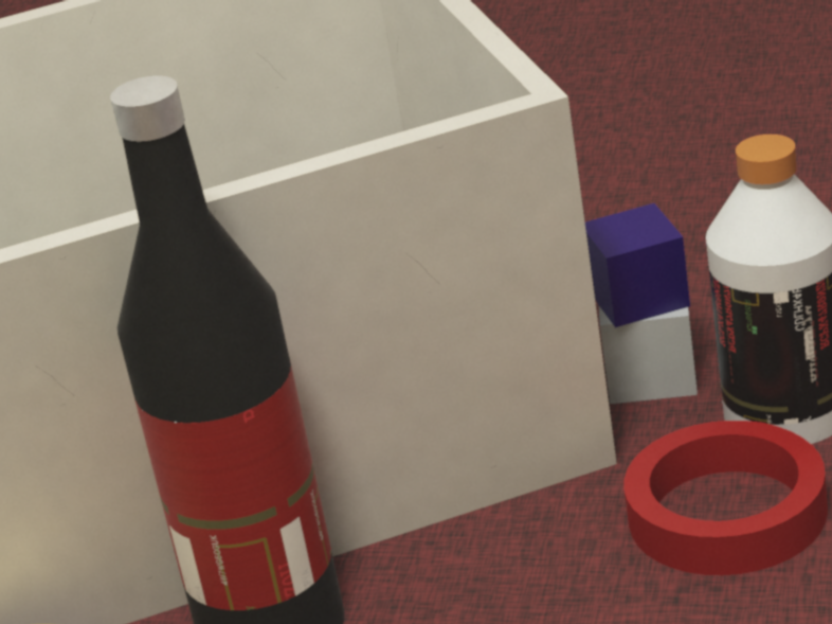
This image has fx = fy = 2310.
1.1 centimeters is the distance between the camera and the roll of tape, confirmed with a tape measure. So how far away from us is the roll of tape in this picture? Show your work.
1.1 centimeters can't be right, so I'll go by the picture.
Real size ≈ 10.0 cm
Edges: (626, 507), (826, 488)
Apparent size = √((826 − 626)² + (507 − 488)²) = 201 px
Distance from the camera = focal length × real size ÷ apparent size = 2310 × 10.0 ÷ 201 = 114.9 cm
